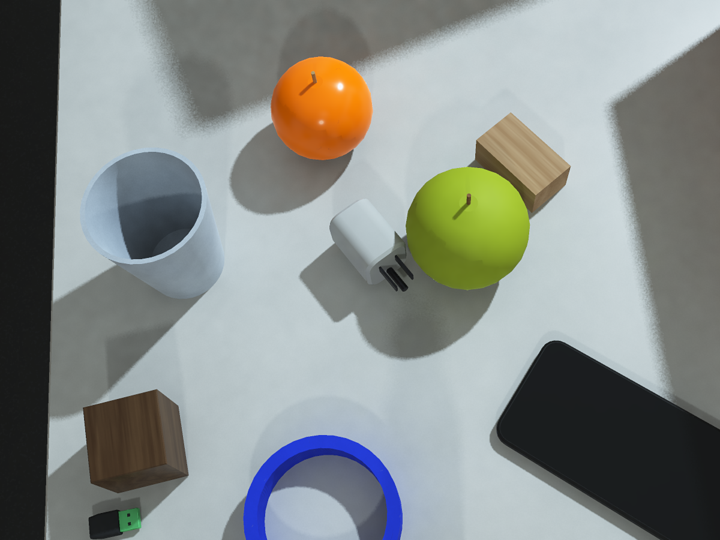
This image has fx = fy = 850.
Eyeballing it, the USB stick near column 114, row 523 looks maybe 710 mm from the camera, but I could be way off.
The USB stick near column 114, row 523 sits 514 mm from the camera.
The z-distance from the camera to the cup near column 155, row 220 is 571 mm.
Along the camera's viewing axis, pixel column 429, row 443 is 522 mm out.
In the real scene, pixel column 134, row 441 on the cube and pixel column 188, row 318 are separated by 102 mm, point to point.
